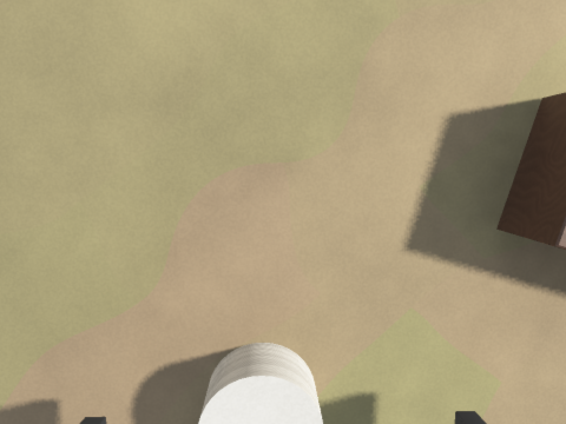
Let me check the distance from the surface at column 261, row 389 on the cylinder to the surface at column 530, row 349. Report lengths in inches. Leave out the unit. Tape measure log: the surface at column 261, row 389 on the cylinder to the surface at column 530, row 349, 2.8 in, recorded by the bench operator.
2.8
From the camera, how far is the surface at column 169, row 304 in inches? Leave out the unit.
4.2
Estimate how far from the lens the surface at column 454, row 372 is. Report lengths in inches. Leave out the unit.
4.3
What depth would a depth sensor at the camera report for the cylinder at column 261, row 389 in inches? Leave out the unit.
3.6
